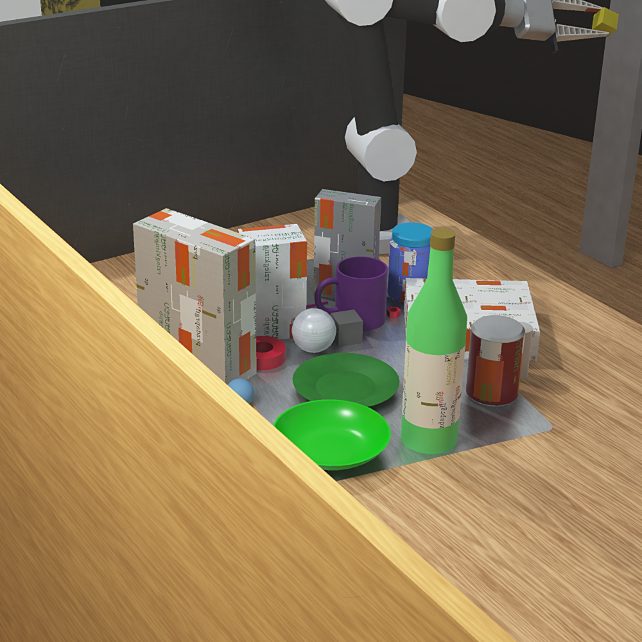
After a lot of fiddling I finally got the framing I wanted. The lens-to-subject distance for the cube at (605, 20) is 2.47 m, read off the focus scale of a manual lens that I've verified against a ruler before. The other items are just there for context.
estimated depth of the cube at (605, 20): 2.47 m
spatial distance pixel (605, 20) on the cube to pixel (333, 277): 0.74 m
